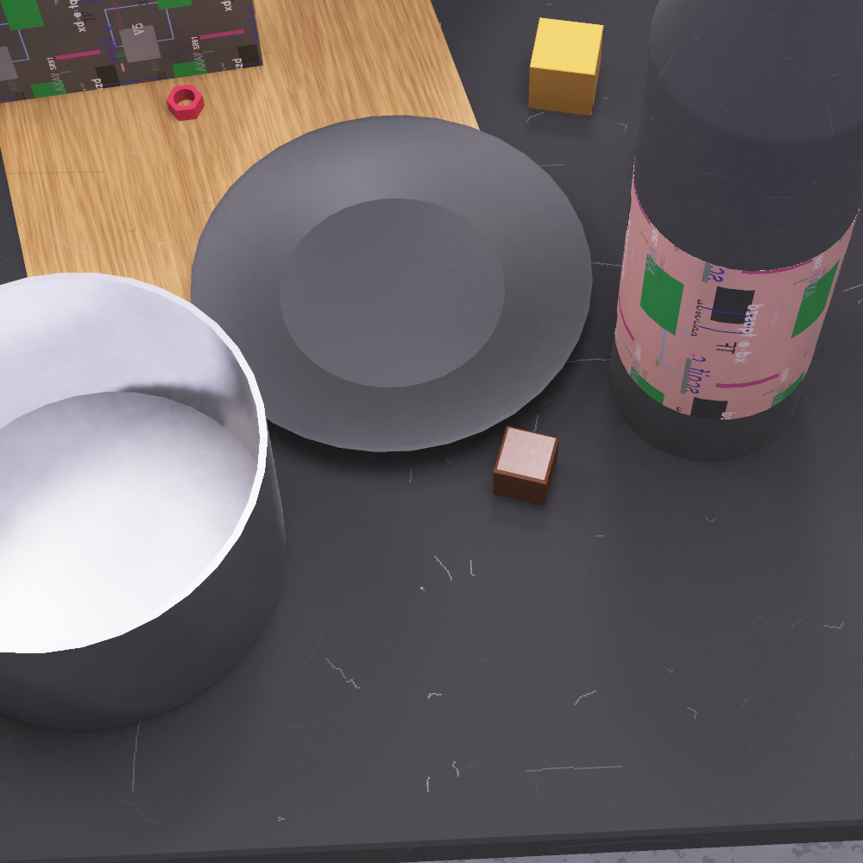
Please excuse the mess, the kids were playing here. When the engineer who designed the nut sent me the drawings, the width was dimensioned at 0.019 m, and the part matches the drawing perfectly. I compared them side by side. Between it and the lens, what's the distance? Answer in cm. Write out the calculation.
Real size = 1.9 cm (given)
Edge pixels: (167, 106), (202, 99)
Size in pixels = √((202 − 167)² + (106 − 99)²) = 36 px
Focal length ≈ 1730 px
Distance from the camera = focal length × real size ÷ size in pixels = 1730 × 1.9 ÷ 36 = 91.3 cm
